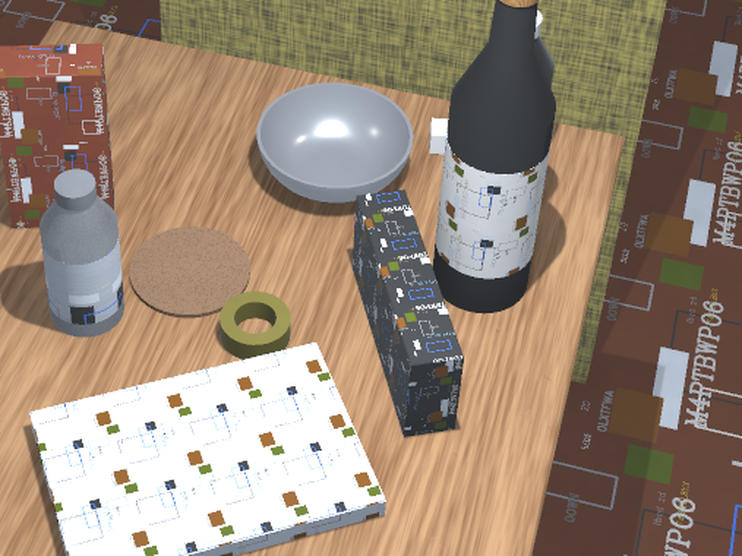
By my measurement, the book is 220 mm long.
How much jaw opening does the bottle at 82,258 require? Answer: 56 mm
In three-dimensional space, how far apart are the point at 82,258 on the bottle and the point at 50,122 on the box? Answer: 126 mm
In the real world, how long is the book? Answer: 220 mm
